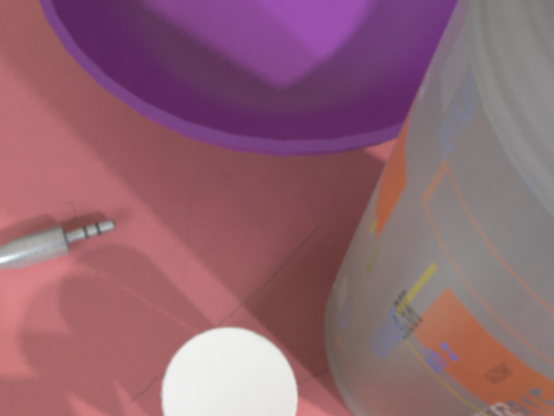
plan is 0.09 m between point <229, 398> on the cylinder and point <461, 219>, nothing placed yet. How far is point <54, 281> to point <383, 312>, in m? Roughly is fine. 0.1
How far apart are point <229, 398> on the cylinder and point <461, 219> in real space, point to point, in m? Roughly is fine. 0.08
